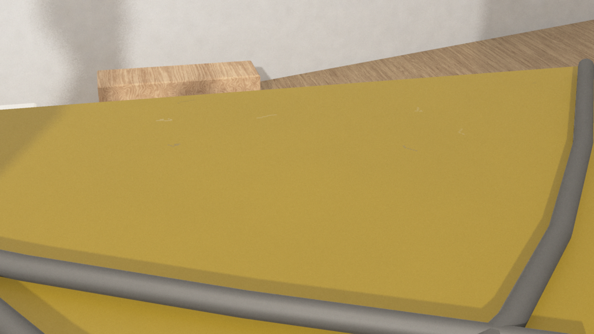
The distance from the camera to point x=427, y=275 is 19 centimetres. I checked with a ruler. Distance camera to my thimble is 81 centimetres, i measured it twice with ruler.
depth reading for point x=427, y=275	19 centimetres
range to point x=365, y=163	24.6 centimetres
